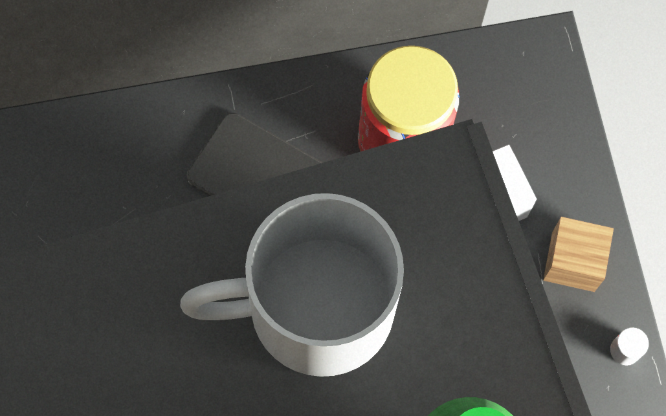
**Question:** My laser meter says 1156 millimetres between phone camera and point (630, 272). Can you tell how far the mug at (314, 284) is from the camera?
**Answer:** ~806 millimetres

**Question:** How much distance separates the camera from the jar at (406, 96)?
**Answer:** ~1070 millimetres

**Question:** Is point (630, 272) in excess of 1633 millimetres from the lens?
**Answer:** No

